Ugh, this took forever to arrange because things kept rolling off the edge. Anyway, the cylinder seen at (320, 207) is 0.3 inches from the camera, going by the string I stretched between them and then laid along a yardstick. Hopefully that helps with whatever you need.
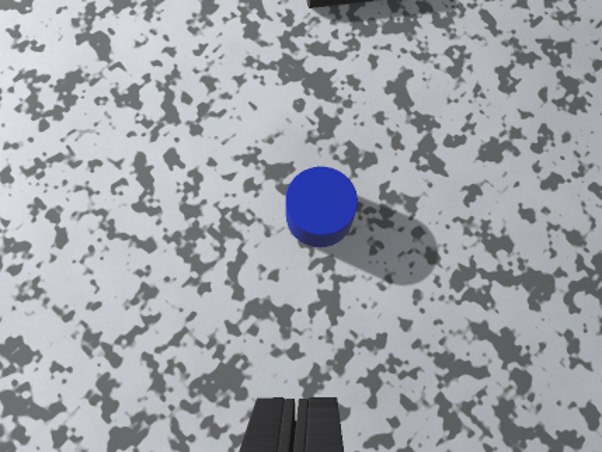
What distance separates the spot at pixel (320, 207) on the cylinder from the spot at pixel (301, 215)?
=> 0.3 inches
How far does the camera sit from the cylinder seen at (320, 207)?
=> That 0.3 inches doesn't fit this picture. I'd estimate 10.7 inches.
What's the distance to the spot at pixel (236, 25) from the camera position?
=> 12.5 inches
